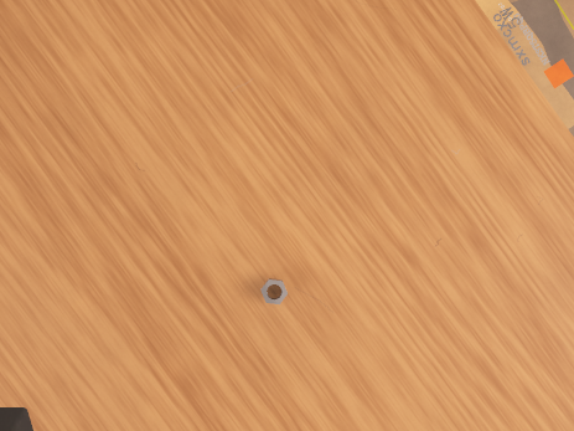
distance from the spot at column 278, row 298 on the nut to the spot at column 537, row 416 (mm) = 159
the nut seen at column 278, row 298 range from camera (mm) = 314
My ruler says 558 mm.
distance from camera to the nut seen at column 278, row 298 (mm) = 558
